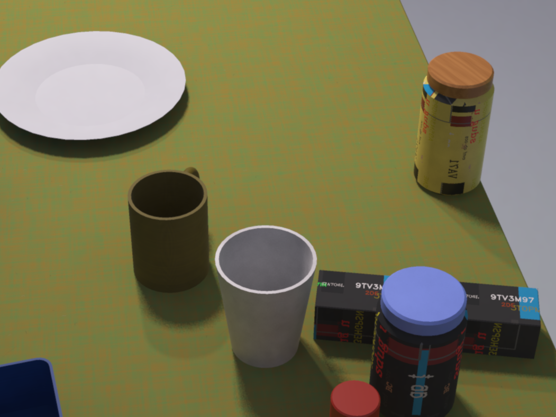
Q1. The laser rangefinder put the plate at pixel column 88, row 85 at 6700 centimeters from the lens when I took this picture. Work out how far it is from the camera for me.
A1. About 134.3 centimeters, going by the photo. Is 6700 centimeters a typo?

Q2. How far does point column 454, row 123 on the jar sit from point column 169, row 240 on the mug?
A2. It comes to 29.4 centimeters.

